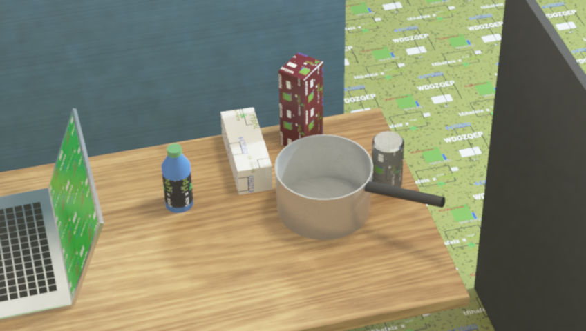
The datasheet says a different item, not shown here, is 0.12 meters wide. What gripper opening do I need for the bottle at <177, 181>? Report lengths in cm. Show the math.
Depth: about 279.6 cm
Edge pixels: (162, 179), (190, 177)
Size in the image = sqrt((190 - 162)^2 + (179 - 177)^2) = 28 px
Focal length: about 1370 px
Actual size = depth * size in the image / focal length = 279.6 * 28 / 1370 = 5.7 cm
